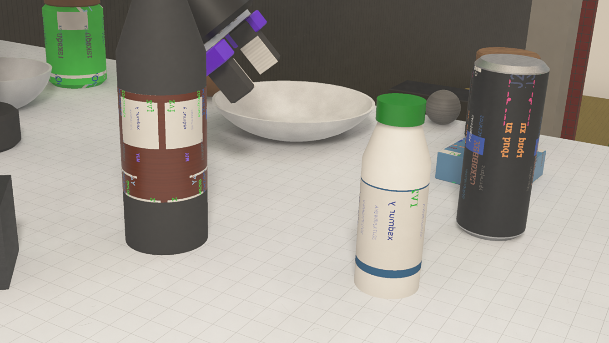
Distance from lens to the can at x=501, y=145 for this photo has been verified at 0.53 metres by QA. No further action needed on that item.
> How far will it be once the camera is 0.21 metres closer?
0.32 metres
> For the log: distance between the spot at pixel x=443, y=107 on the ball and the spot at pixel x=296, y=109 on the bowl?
0.168 metres
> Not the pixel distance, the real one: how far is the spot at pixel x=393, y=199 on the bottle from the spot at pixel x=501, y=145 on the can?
0.125 metres
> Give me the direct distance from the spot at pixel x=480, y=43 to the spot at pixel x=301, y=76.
1.555 metres
